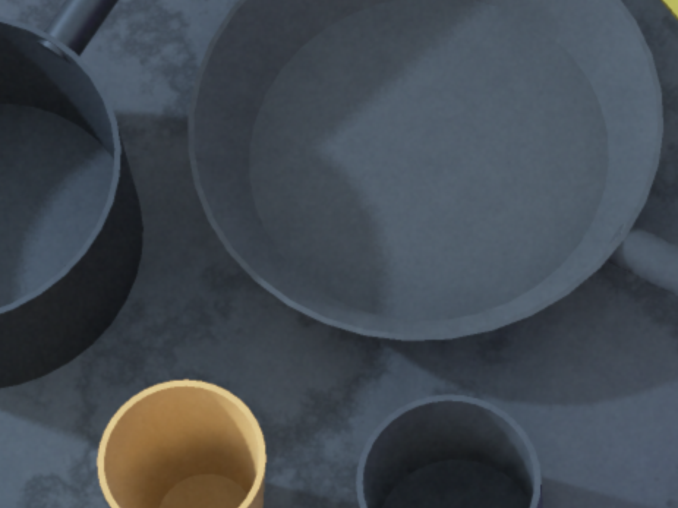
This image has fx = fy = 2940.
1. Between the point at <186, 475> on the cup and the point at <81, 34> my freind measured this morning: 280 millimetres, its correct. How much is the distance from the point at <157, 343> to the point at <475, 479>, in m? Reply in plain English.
I get 0.22 m.
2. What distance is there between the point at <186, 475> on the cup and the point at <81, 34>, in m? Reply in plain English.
I get 0.28 m.
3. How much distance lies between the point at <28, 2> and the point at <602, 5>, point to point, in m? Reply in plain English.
It comes to 0.38 m.
